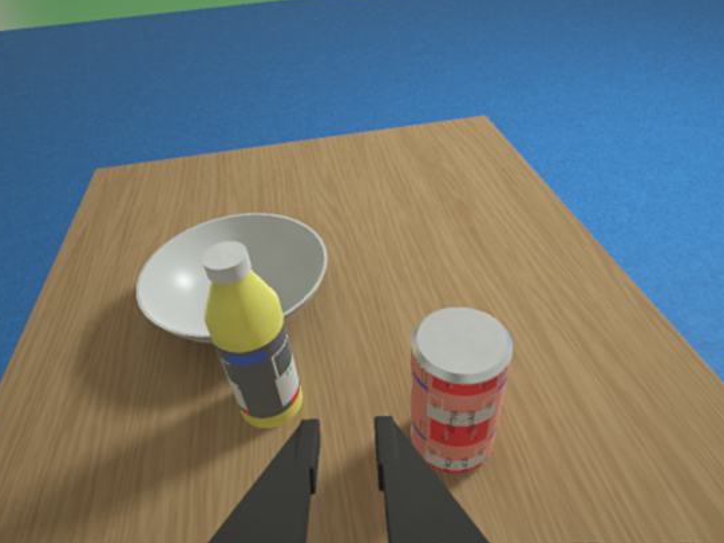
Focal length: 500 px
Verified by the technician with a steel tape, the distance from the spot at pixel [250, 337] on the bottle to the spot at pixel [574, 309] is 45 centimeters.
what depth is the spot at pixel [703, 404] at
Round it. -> Roughly 56 centimeters.
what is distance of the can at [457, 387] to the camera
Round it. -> Roughly 41 centimeters.
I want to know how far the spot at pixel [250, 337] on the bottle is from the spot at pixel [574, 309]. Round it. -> 45 centimeters.
